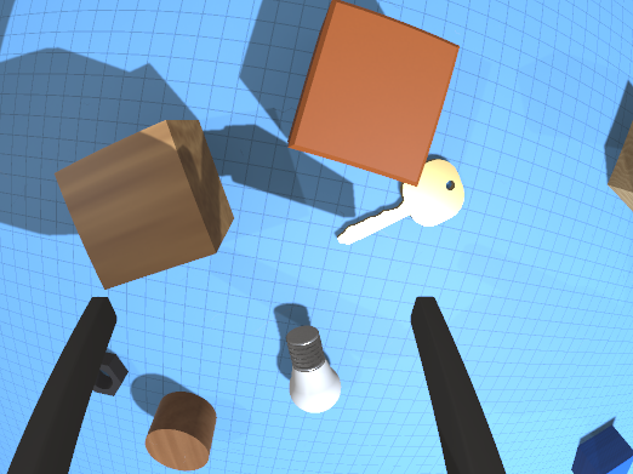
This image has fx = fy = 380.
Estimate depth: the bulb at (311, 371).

approx. 144 mm

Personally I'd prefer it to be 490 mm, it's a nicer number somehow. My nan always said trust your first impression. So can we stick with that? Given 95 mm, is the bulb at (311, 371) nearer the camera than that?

no

